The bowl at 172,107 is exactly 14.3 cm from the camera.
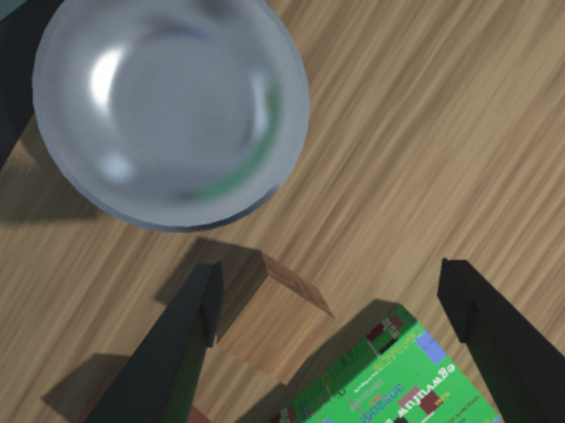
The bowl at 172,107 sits 14.3 cm from the camera.
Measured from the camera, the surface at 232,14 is 13.3 cm away.
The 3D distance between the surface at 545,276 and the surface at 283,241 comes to 12 cm.
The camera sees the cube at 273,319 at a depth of 13.6 cm.
